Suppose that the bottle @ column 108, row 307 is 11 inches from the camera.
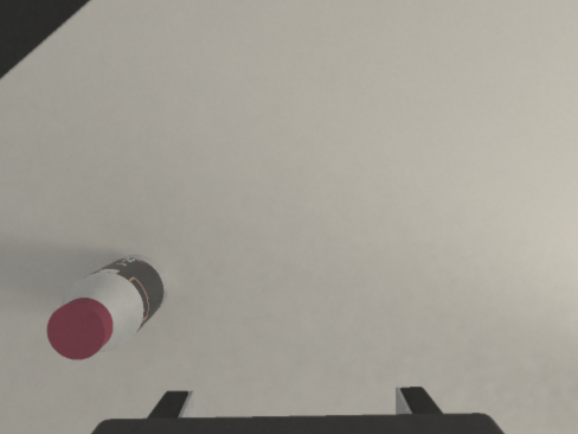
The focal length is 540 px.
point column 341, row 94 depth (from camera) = 14.1 inches
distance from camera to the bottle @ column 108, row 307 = 11 inches
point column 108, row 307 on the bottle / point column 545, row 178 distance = 11.4 inches
